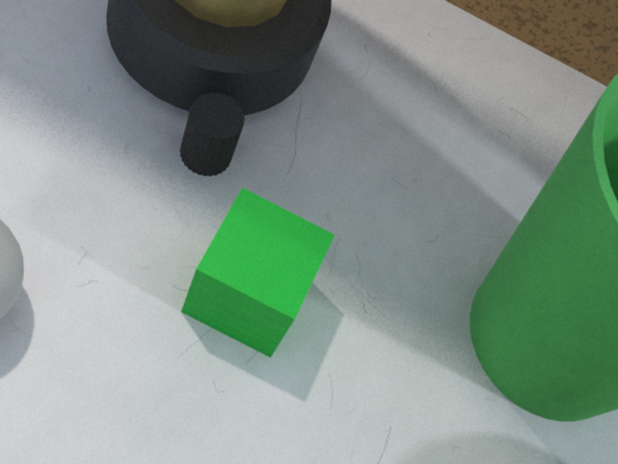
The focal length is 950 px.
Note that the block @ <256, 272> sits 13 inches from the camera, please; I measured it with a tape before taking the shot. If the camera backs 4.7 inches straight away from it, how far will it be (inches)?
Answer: 17.7 inches.
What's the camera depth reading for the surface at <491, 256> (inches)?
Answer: 16 inches.
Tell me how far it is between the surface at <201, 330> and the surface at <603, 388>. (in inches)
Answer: 5.8 inches.
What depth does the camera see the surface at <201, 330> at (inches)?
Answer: 14 inches.
